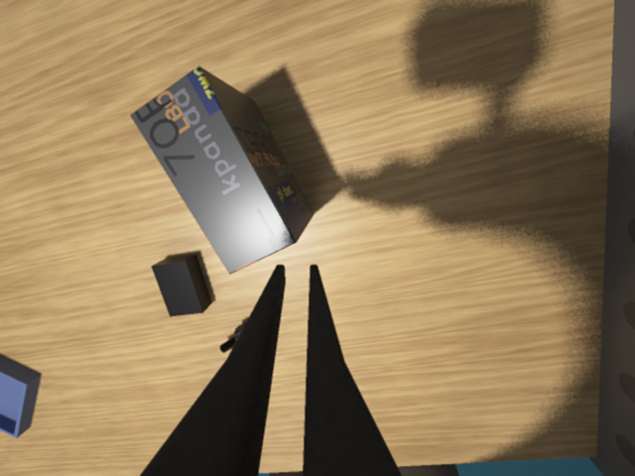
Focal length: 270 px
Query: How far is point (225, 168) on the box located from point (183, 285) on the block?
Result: 0.131 metres.
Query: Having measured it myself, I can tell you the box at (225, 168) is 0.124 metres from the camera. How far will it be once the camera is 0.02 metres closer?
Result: 0.104 metres.
